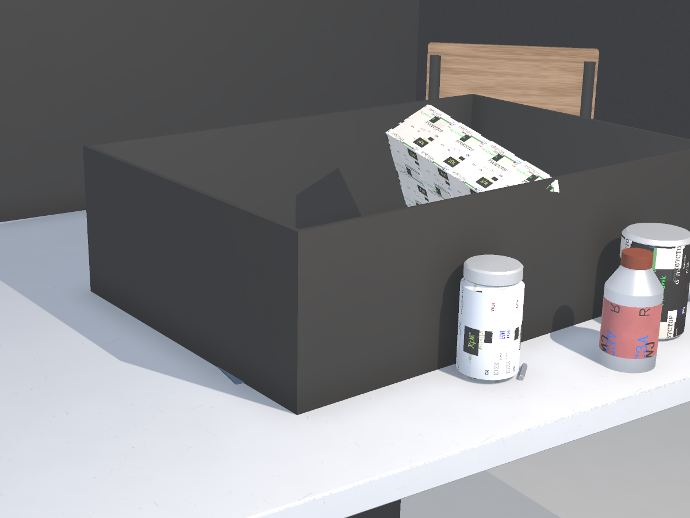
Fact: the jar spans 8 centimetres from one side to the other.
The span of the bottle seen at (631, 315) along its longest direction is 16.4 centimetres.
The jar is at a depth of 142.7 centimetres.
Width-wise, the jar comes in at 8 centimetres.
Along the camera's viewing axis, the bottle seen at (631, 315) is 147.7 centimetres out.
